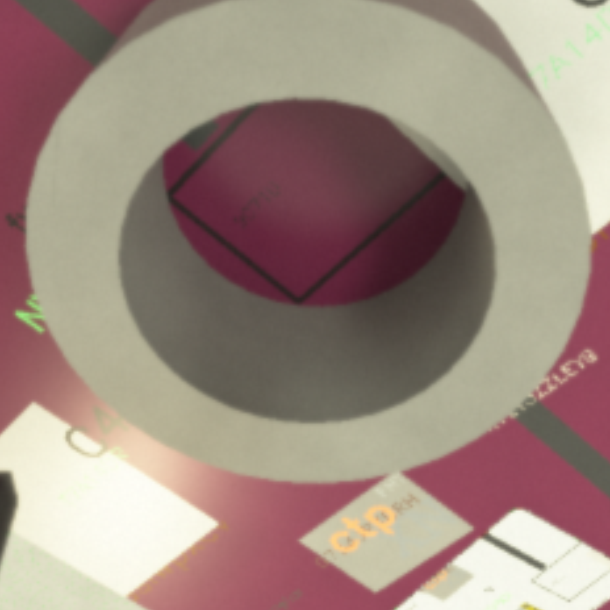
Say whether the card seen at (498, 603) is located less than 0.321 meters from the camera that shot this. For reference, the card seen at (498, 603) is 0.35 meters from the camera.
no
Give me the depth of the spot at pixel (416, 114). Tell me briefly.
The distance from the camera to the spot at pixel (416, 114) is 0.181 meters.
